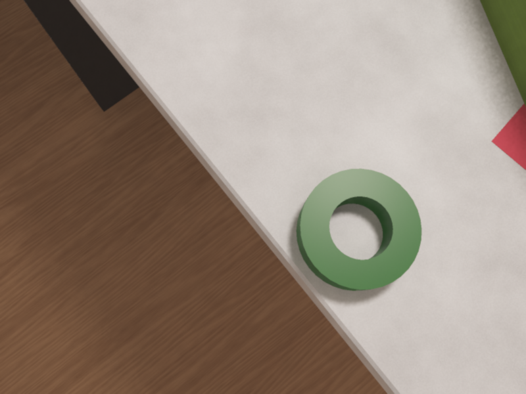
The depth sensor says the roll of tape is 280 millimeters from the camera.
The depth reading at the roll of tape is 280 millimeters.
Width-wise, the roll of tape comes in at 69 millimeters.
